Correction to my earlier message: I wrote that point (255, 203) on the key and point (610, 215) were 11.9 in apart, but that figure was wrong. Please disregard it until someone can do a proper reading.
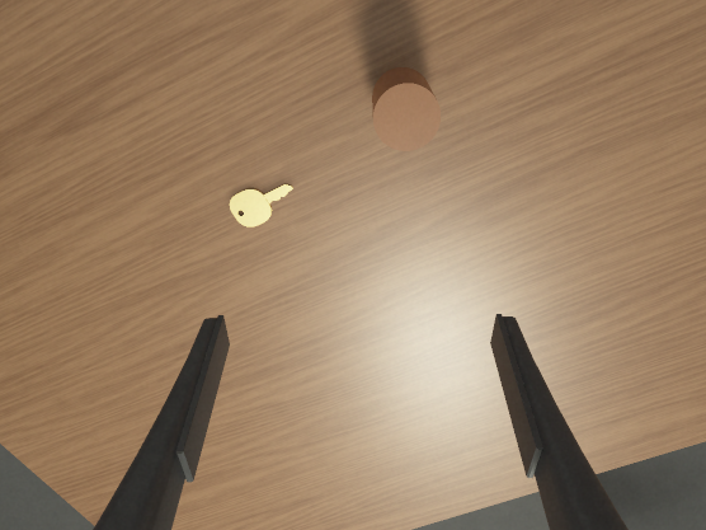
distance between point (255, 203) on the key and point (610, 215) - 9.2 in
